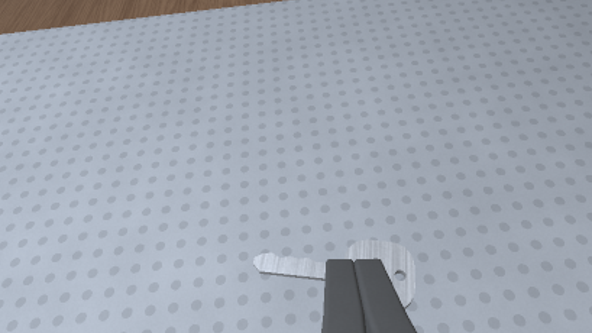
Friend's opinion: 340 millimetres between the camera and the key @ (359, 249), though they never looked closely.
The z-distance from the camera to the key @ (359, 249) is 157 millimetres.
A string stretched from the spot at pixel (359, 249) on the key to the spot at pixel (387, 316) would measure 55 millimetres.
